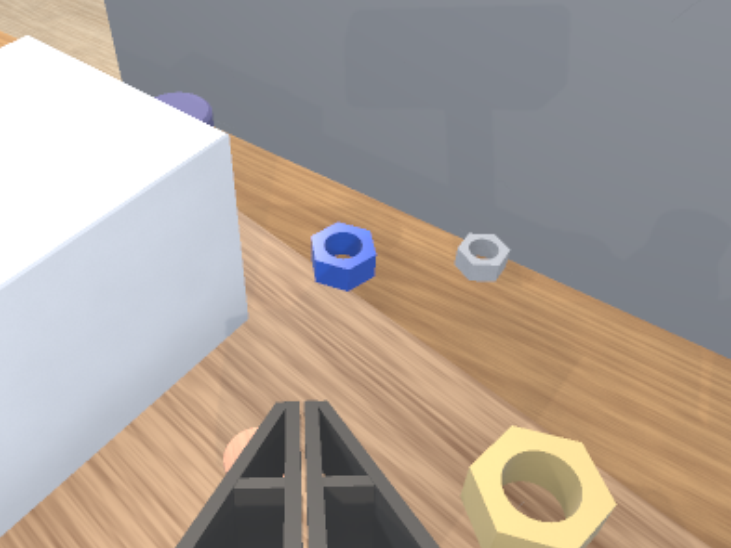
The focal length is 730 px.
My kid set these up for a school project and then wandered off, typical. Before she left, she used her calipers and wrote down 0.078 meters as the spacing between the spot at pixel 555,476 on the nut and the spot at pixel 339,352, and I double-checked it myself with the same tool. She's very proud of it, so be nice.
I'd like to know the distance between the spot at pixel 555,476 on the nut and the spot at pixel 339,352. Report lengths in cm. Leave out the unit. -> 7.8
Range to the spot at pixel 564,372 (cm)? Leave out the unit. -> 24.5
